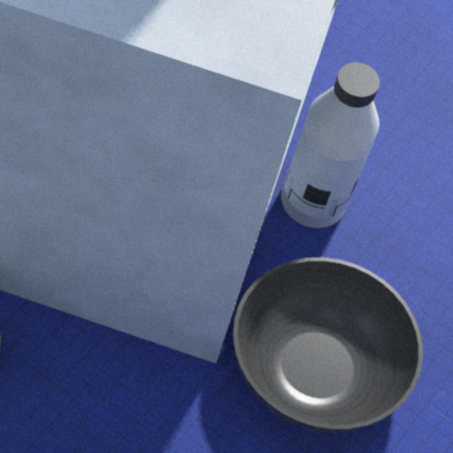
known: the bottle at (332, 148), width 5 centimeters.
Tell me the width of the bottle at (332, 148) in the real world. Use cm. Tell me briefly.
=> The physical width of the bottle at (332, 148) comes out to 5 centimeters.
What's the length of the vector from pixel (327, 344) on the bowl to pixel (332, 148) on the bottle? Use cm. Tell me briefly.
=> The distance from pixel (327, 344) on the bowl to pixel (332, 148) on the bottle is 14.7 centimeters.
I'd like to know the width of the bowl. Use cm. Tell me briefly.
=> Width-wise, the bowl comes in at 13.6 centimeters.
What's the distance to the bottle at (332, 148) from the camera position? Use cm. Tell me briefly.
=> The camera sees the bottle at (332, 148) at a depth of 106.7 centimeters.
